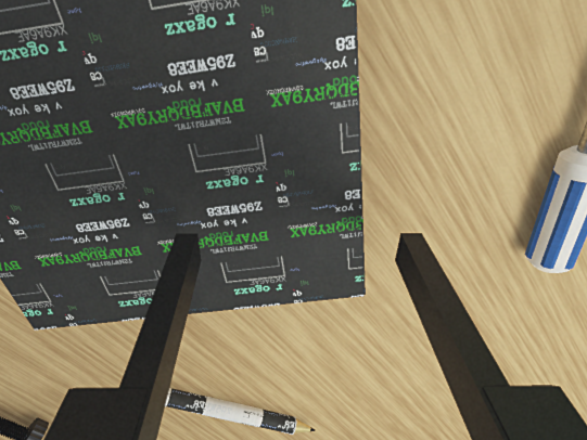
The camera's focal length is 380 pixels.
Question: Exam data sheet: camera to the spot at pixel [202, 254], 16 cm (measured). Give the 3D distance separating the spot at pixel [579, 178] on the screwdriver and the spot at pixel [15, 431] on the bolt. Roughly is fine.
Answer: 35 cm

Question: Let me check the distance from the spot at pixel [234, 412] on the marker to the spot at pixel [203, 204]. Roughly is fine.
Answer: 17 cm

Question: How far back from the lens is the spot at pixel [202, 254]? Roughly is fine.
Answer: 16 cm

